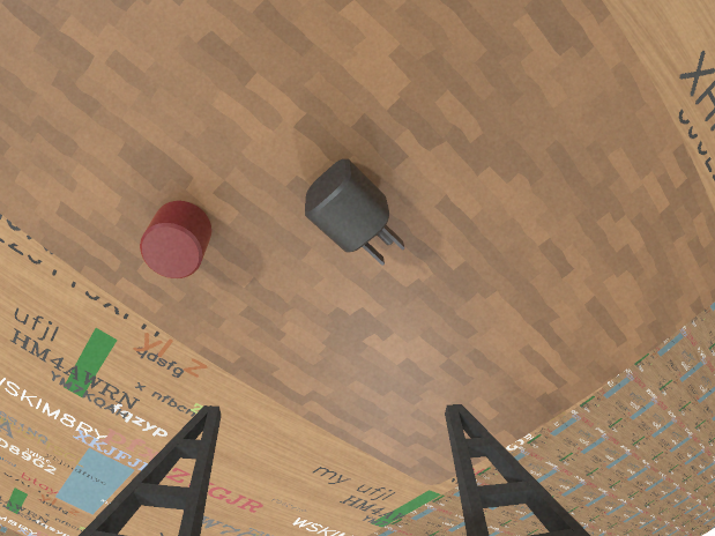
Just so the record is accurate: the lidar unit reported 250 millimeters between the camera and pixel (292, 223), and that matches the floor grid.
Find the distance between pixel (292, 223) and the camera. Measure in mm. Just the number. 250
